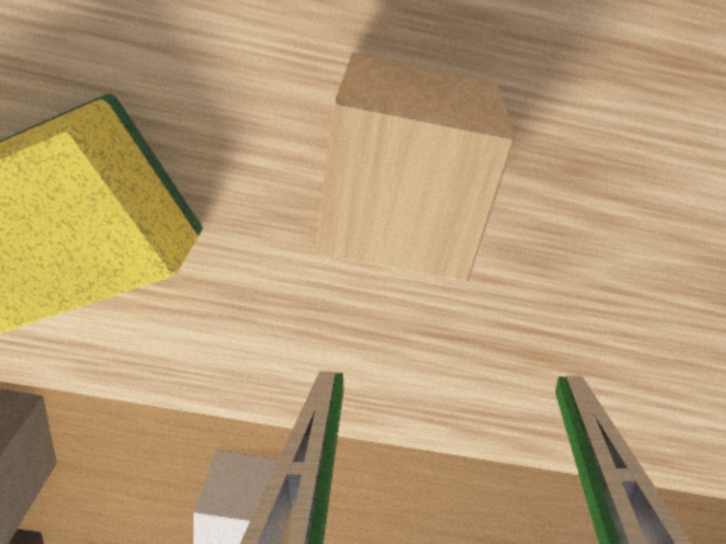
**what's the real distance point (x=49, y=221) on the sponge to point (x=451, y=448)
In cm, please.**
Roughly 22 cm.

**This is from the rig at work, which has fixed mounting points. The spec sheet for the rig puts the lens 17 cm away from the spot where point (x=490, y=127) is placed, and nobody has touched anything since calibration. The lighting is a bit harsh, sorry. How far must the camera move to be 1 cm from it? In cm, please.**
16 cm.

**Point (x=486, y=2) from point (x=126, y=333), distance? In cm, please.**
Roughly 23 cm.

